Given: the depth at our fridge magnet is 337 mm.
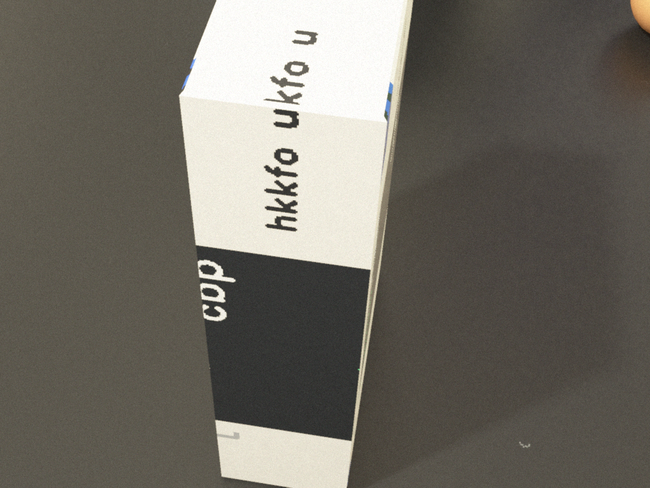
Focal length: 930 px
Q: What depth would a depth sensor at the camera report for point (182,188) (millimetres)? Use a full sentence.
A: In camera coordinates, point (182,188) has a depth of 384 mm.
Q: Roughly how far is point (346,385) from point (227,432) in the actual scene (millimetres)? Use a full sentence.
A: The vector from point (346,385) to point (227,432) has a length of 49 mm.
